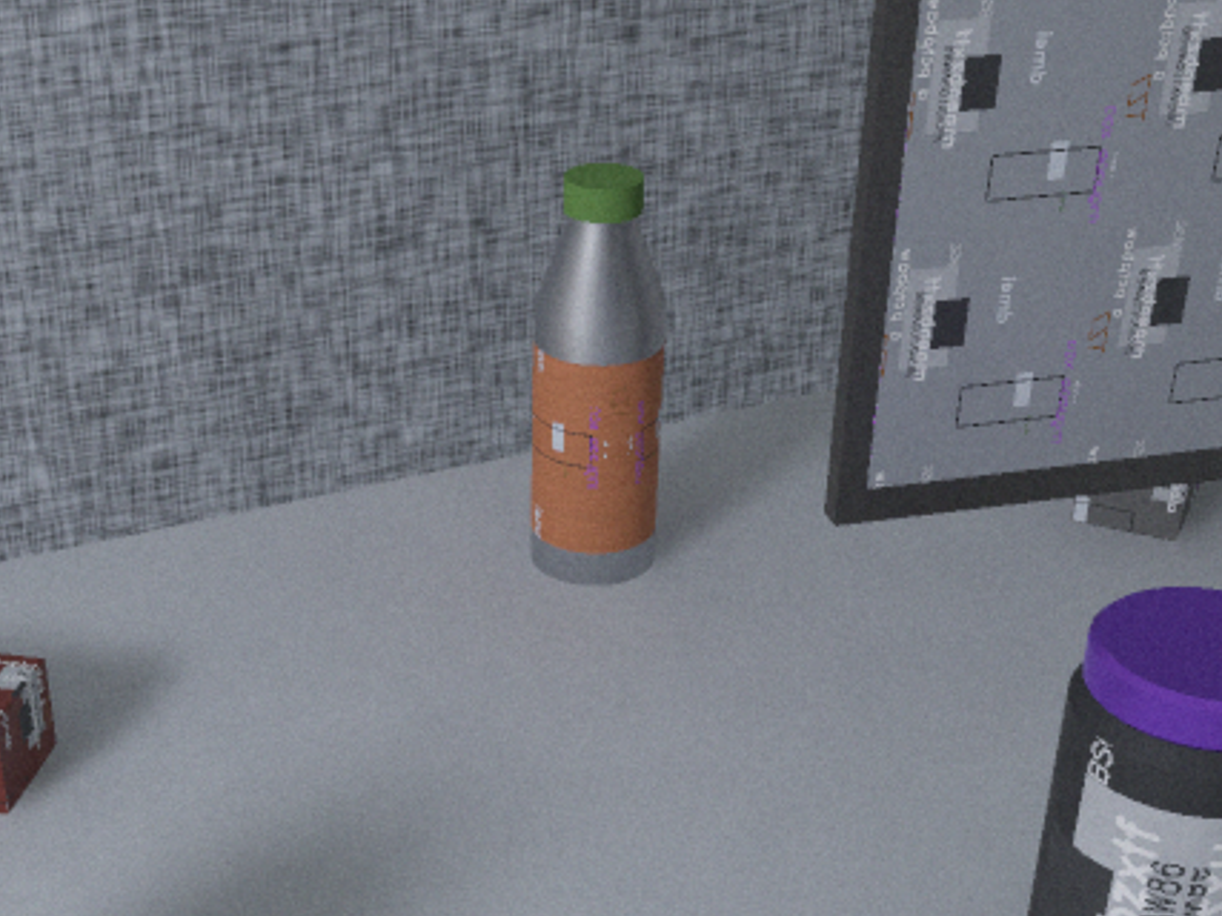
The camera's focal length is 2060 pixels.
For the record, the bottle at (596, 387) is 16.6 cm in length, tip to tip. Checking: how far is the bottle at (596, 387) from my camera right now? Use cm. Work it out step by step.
Physical span = 16.6 cm (from the question)
Edges: (587, 585), (607, 165)
Span in pixels = sqrt((607 - 587)^2 + (585 - 165)^2) = 420 px
Distance = focal length * physical span / span in pixels = 2060 * 16.6 / 420 = 81.4 cm
